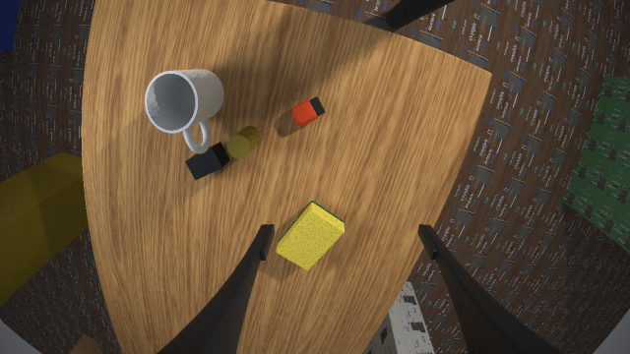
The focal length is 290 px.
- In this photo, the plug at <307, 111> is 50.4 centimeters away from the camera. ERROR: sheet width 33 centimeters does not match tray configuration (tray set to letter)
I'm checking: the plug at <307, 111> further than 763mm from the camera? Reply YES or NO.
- NO
